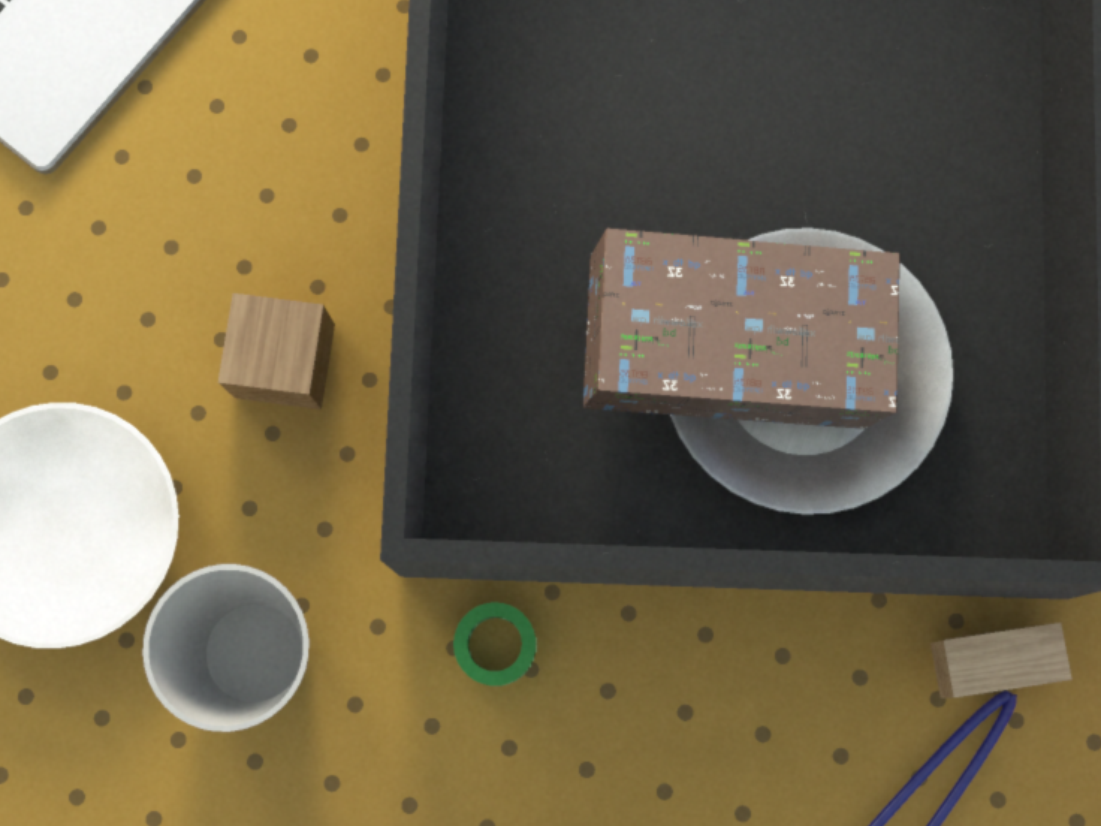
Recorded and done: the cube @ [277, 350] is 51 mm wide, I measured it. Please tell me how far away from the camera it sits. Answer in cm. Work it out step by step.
Real size = 5.1 cm (your figure)
Opposite edges: (225, 343), (328, 358)
Size in pixels = sqrt((328 - 225)^2 + (358 - 343)^2) = 104 px
Focal length: about 1850 px
Distance = focal length * real size / size in pixels = 1850 * 5.1 / 104 = 90.7 cm
